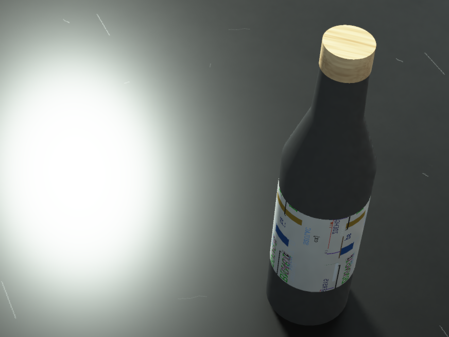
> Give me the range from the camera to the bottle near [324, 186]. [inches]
21.8
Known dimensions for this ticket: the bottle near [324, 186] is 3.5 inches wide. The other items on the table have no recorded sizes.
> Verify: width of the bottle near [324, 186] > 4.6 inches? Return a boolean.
false
